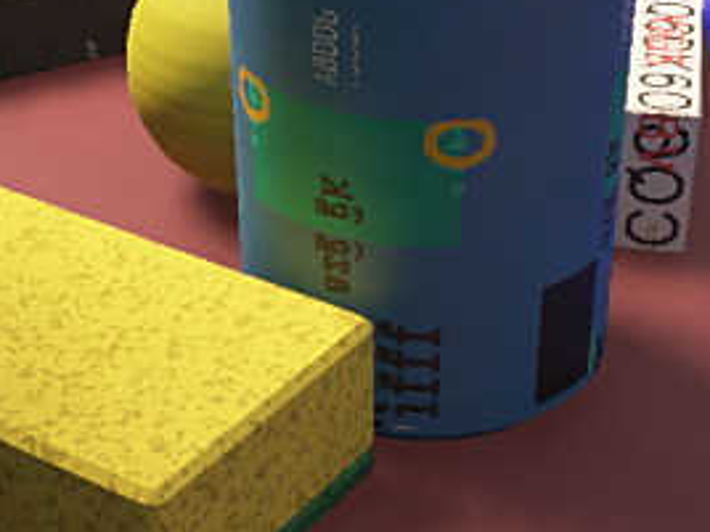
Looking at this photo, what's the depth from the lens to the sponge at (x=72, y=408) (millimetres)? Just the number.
296
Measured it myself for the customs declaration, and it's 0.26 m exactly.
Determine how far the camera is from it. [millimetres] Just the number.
260
